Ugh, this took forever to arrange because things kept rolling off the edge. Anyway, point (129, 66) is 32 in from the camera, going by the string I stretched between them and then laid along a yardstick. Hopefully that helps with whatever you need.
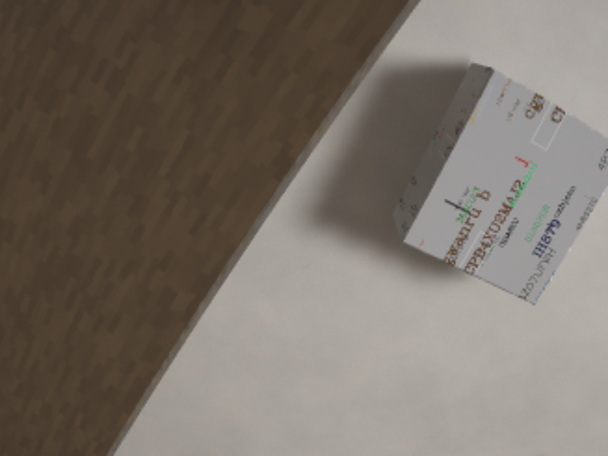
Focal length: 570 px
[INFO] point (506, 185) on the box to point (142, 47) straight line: 30 in
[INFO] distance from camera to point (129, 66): 32 in
